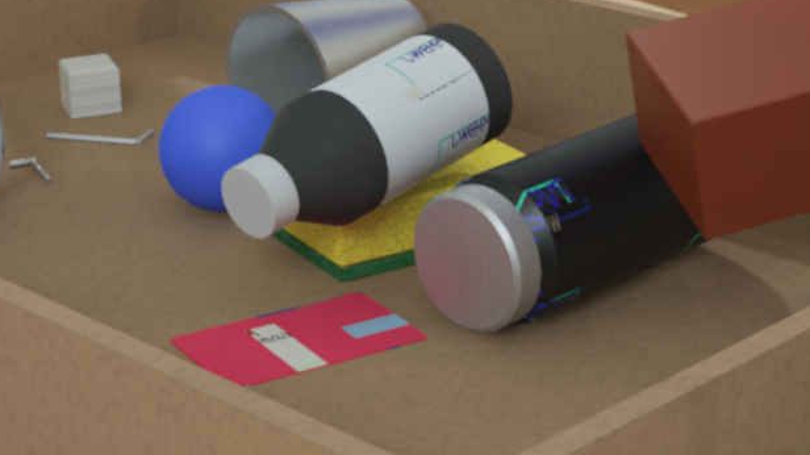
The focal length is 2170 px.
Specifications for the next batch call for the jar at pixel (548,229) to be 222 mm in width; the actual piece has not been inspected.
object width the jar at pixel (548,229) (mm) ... 59
